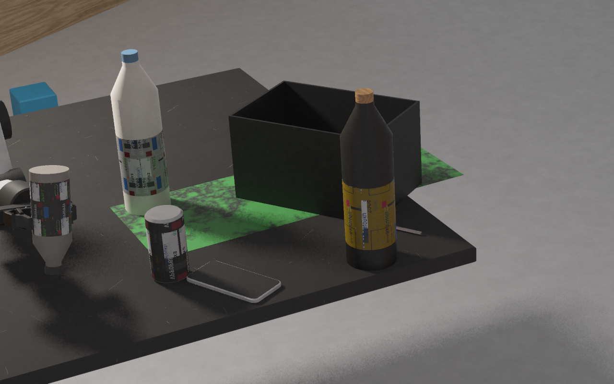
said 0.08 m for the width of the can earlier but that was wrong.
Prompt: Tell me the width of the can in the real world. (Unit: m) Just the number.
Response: 0.06

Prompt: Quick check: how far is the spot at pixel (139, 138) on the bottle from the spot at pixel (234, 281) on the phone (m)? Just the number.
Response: 0.37

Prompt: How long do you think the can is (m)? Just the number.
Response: 0.13

